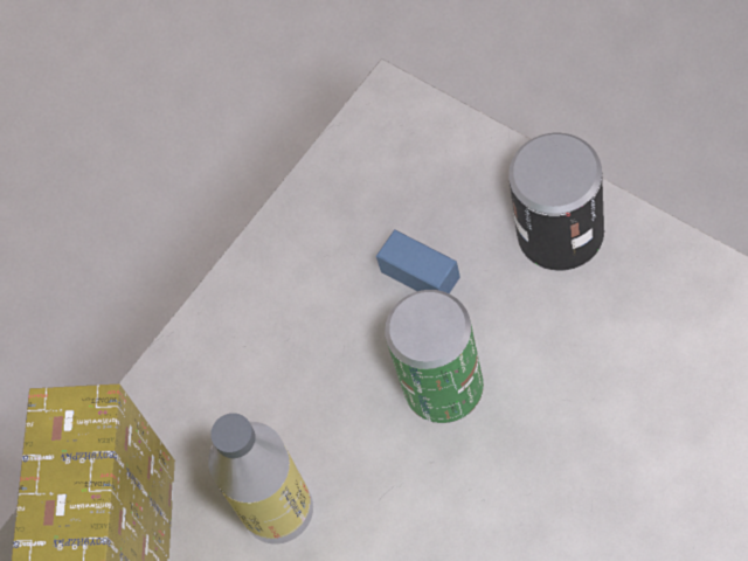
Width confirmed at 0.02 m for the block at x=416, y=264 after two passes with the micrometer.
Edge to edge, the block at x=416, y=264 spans 0.02 m.
